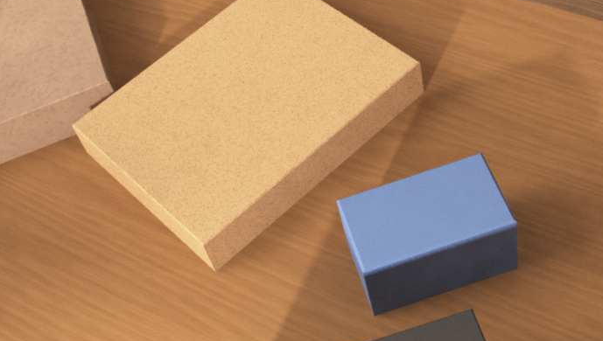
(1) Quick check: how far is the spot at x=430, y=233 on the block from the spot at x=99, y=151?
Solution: 218 millimeters
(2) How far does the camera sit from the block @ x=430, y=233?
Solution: 513 millimeters
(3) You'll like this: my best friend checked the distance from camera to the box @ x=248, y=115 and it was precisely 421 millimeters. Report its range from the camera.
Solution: 421 millimeters
